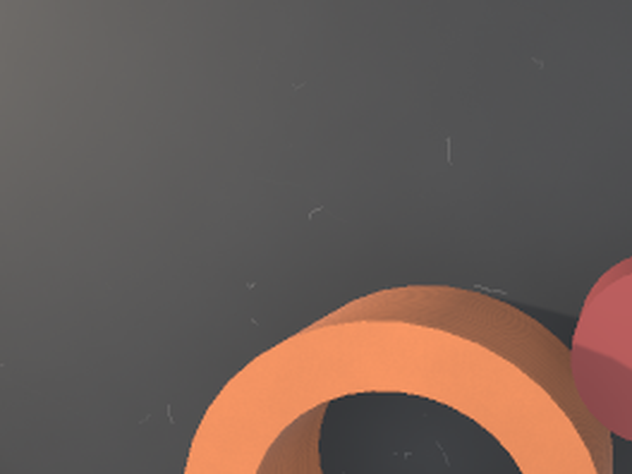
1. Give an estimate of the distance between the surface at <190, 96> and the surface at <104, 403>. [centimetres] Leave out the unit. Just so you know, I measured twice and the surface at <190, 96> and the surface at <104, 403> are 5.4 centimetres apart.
5.4
